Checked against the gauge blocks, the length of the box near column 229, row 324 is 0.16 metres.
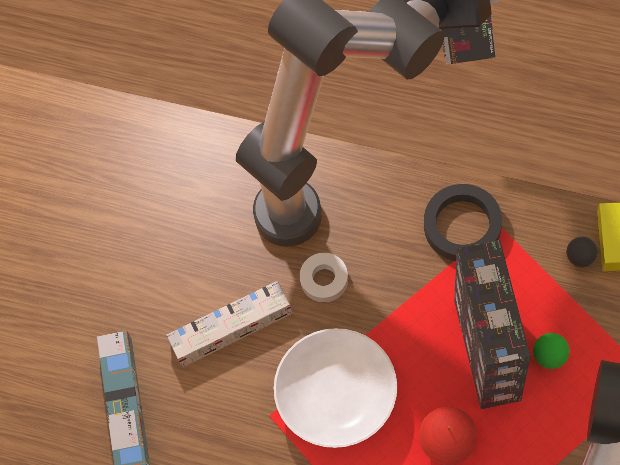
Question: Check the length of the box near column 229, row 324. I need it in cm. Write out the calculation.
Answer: True size = 16.0 cm, as given
There's nothing to calculate: the length is 16.0 cm.
